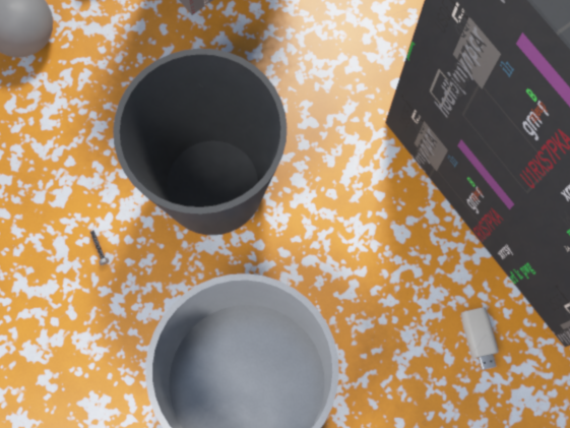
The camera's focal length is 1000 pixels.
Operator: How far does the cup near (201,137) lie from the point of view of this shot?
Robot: approx. 55.8 centimeters
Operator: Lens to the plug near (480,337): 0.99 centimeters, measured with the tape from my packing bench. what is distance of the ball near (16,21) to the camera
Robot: approx. 54.4 centimeters
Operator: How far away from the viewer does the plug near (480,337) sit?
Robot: That 0.99 centimeters doesn't fit this picture. I'd estimate 53.4 centimeters.
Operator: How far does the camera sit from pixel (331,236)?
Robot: approx. 55.5 centimeters
